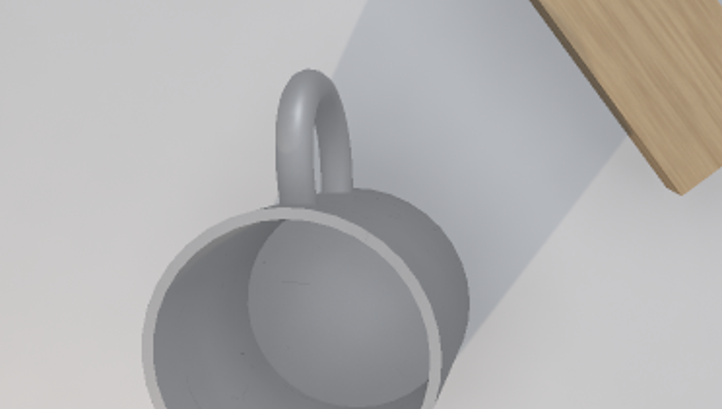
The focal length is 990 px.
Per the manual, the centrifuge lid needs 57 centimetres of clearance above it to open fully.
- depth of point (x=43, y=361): 36.8 centimetres
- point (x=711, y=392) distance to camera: 32.2 centimetres
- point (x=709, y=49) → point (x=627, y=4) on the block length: 2.7 centimetres
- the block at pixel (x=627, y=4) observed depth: 27.9 centimetres
